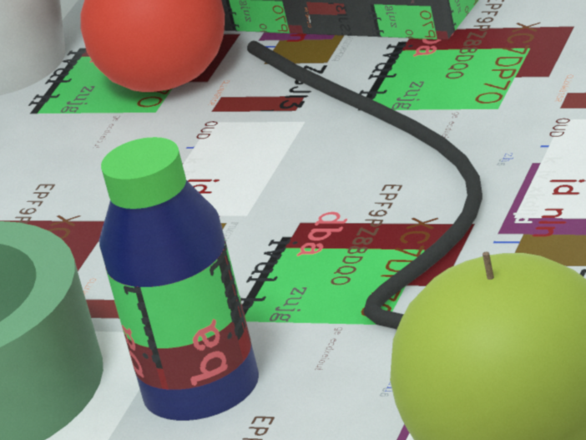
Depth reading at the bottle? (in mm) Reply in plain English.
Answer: Somewhere near 1056 millimeters.
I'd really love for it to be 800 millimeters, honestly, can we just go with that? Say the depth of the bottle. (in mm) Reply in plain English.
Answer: 1056 millimeters from the camera.
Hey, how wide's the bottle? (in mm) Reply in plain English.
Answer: Around 46 millimeters, I'd say.
